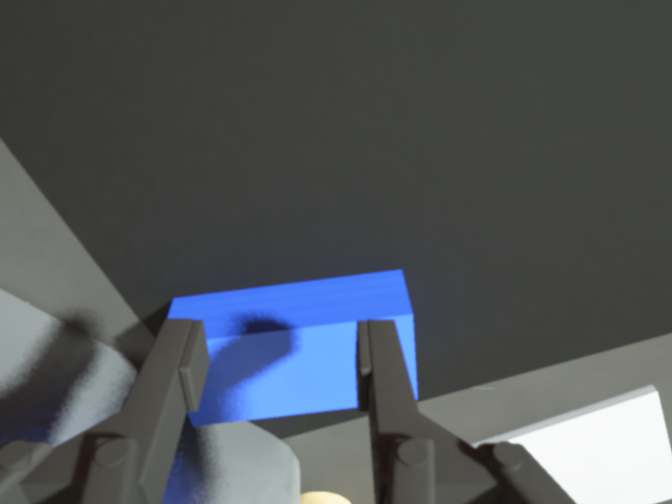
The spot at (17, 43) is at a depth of 0.12m.
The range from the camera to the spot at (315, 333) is 0.15m.
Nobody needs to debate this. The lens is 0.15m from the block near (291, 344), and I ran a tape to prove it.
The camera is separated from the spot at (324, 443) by 0.21m.
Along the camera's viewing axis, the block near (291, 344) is 0.15m out.
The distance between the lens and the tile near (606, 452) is 0.21m.
